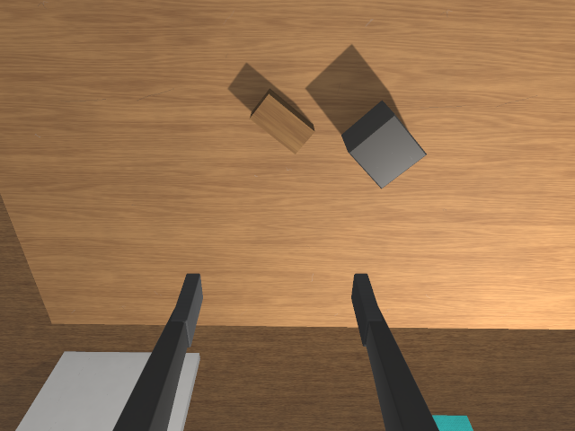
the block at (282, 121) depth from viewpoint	16 inches
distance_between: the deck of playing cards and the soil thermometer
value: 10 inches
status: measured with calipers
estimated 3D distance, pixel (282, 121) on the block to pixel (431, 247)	11 inches
